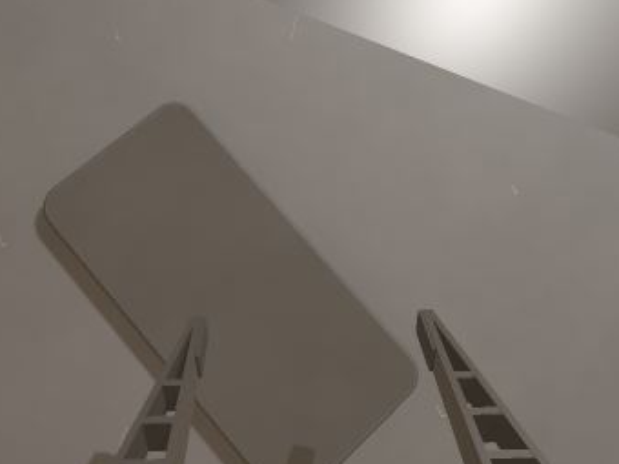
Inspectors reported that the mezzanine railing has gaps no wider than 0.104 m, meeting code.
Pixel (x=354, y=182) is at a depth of 0.232 m.
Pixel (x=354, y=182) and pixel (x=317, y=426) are 0.102 m apart.
